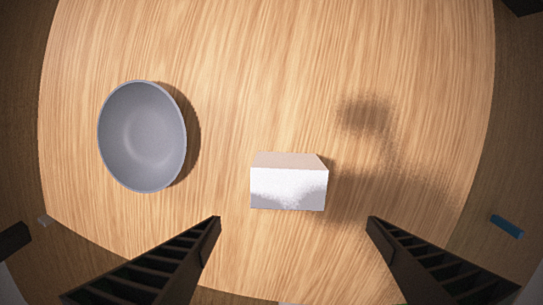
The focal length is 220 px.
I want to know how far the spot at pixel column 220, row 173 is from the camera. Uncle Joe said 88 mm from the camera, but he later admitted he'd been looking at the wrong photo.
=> The depth is 252 mm.
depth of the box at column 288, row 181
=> 179 mm from the camera.
